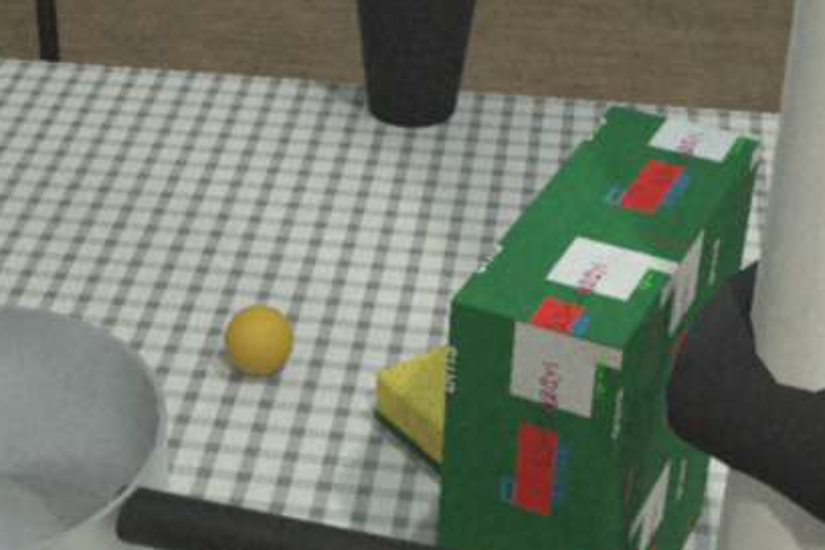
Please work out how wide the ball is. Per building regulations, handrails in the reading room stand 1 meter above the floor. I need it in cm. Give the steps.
Distance from the camera ≈ 87.6 cm
Edges: (225, 339), (292, 339)
Span in pixels = 292 - 225 = 67 px
Focal length ≈ 1800 px
Physical span = distance from the camera × span in pixels / focal length = 87.6 × 67 / 1800 = 3.3 cm
